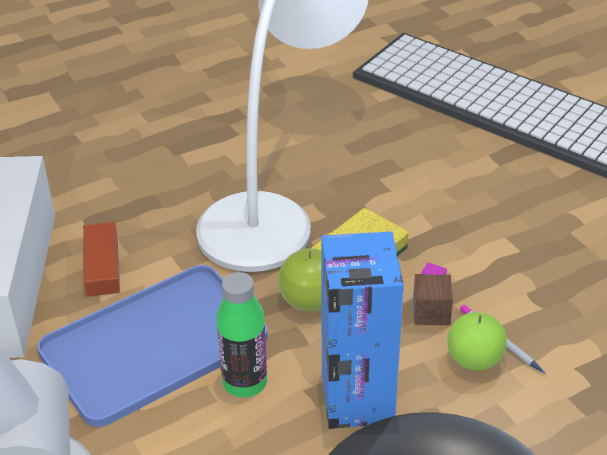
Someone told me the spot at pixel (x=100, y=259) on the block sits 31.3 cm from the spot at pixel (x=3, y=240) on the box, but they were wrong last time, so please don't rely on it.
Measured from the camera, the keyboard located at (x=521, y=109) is 148 cm away.
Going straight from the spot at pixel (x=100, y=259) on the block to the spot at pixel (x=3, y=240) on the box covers 11.9 cm.
